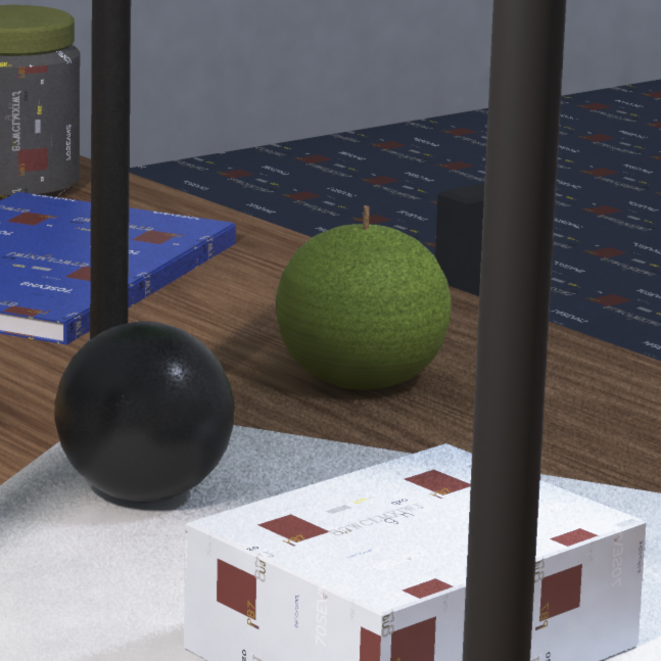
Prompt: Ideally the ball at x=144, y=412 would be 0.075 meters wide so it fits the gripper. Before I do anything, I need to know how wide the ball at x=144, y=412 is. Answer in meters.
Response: roughly 0.065 meters

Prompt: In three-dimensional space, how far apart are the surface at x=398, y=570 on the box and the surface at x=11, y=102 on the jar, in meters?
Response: roughly 0.646 meters

